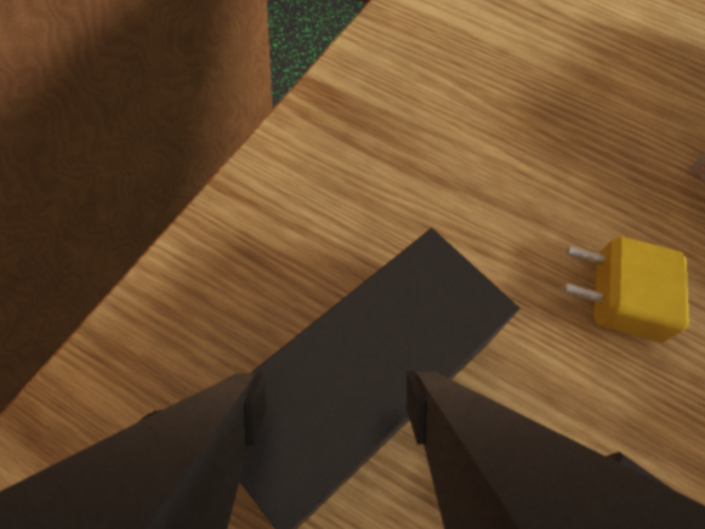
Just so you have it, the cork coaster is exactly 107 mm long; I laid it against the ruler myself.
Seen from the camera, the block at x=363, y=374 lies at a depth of 181 mm.
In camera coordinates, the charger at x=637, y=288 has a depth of 227 mm.
